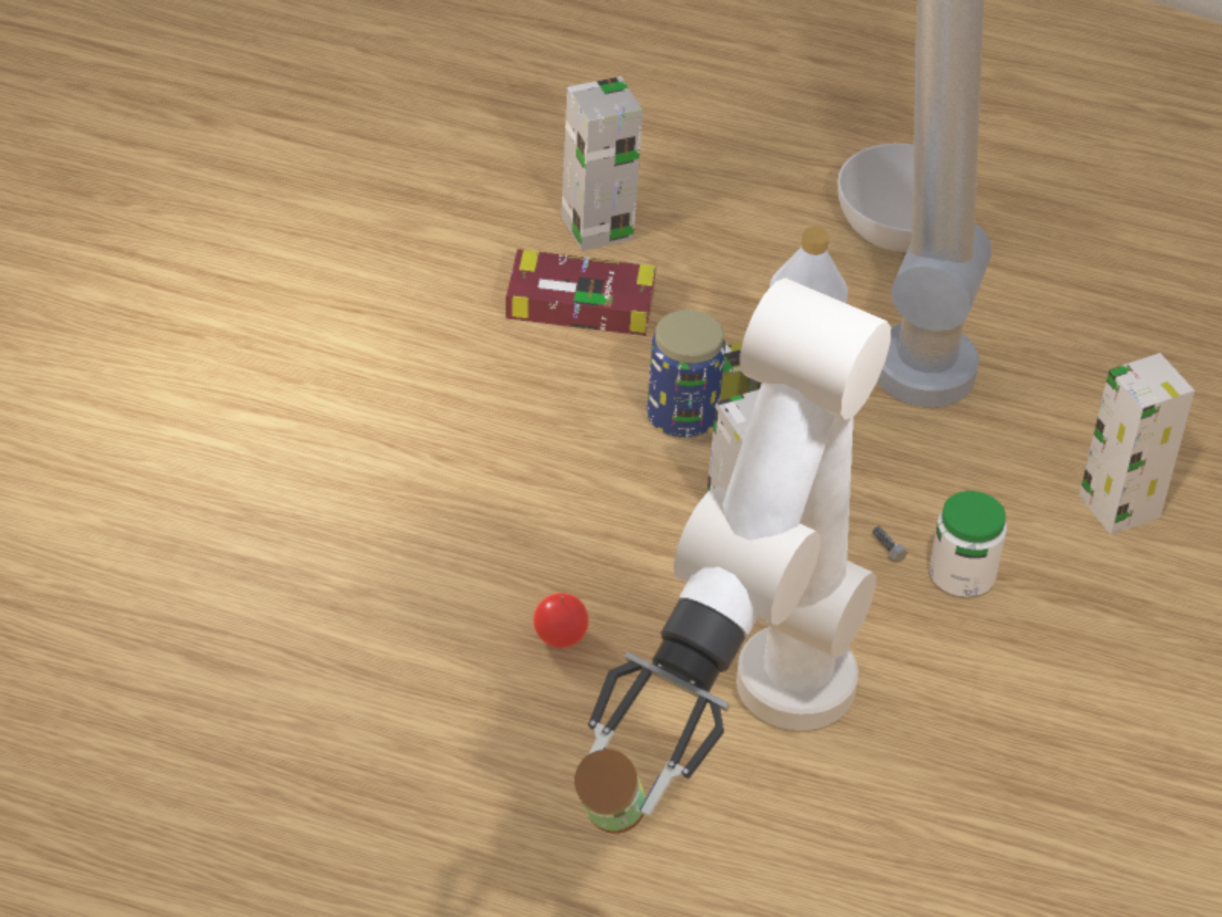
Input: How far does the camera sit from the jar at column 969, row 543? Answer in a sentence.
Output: The camera sees the jar at column 969, row 543 at a depth of 3.09 m.
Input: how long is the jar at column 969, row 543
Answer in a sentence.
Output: The true length of the jar at column 969, row 543, not its pixel size, is 0.12 m.
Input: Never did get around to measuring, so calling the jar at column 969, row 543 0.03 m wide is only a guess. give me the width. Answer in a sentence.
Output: Measured across, the jar at column 969, row 543 comes to 0.07 m.
